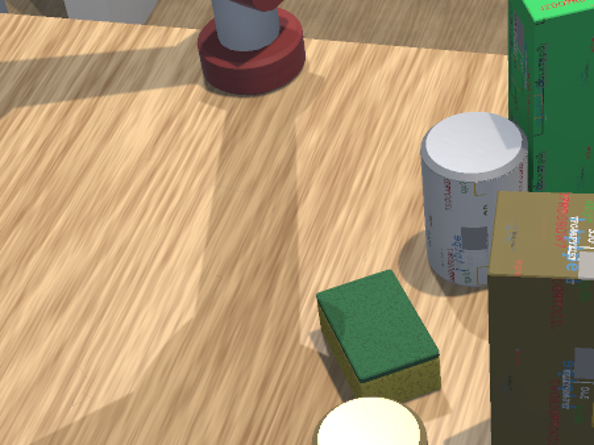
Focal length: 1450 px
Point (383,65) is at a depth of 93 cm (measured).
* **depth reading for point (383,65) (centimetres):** 93
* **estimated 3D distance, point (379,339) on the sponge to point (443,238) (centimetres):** 7.3
